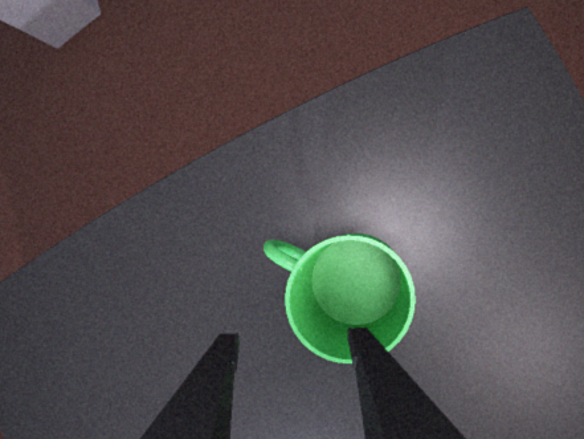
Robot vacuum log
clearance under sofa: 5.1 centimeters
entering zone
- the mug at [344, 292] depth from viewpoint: 37 centimeters
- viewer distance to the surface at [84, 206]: 117 centimeters
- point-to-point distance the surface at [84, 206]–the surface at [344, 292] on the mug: 109 centimeters
